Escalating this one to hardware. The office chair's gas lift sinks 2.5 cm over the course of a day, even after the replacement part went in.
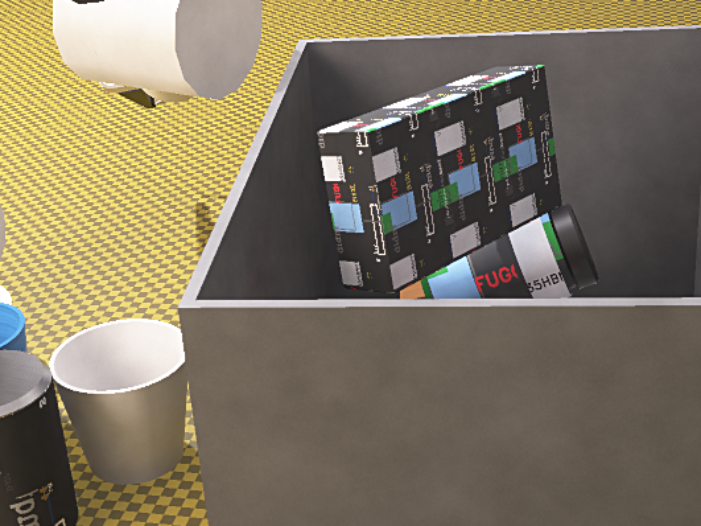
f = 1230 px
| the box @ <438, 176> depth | 70 cm |
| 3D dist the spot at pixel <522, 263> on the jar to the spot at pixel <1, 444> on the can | 33 cm |
